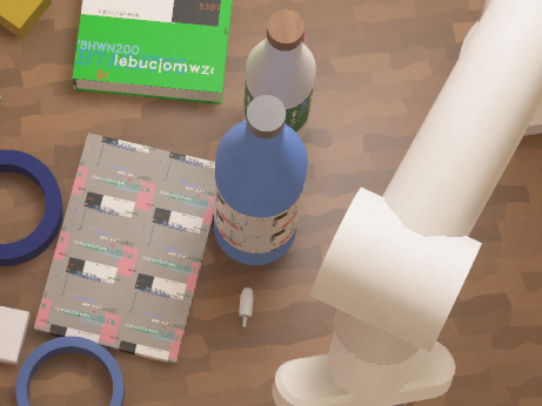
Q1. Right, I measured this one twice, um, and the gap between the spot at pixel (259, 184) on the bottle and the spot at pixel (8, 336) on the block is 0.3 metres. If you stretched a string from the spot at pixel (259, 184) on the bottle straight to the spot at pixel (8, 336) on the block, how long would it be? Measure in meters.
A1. 0.3

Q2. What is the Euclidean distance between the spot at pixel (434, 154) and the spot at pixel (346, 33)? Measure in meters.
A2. 0.4

